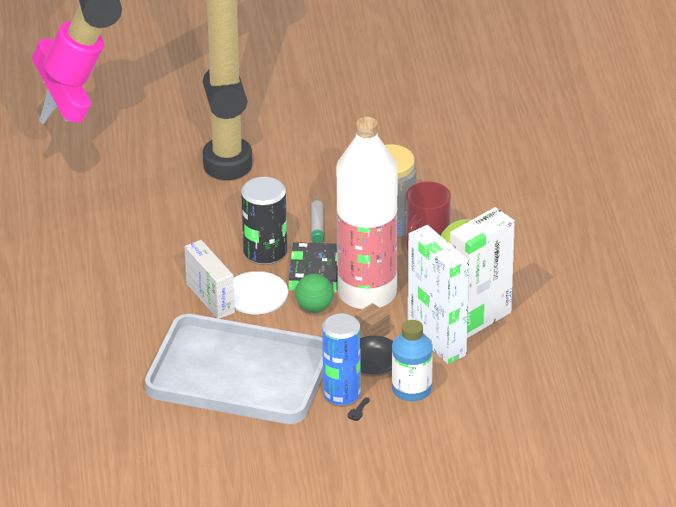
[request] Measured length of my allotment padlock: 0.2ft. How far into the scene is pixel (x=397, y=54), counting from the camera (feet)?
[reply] 16.6ft
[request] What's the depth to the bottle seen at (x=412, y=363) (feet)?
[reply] 14.3ft
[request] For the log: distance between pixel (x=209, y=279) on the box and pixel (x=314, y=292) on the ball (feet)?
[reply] 0.5ft
